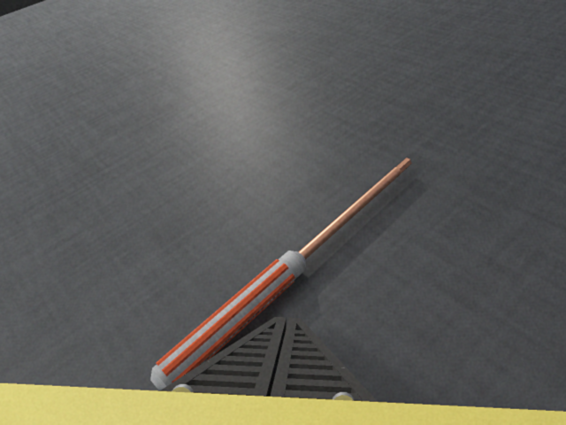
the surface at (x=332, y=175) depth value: 24.3 cm.
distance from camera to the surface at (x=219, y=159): 27.7 cm.
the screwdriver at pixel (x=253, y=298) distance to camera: 17.8 cm.
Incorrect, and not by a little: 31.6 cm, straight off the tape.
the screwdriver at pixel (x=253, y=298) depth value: 31.6 cm.
